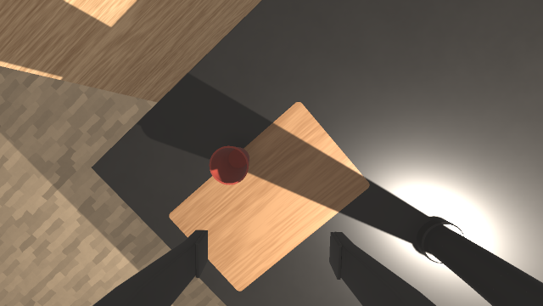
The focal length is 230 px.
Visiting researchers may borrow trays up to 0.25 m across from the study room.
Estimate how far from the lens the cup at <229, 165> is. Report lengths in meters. 0.472 m.
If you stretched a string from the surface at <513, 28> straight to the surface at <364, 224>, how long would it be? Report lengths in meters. 0.487 m.
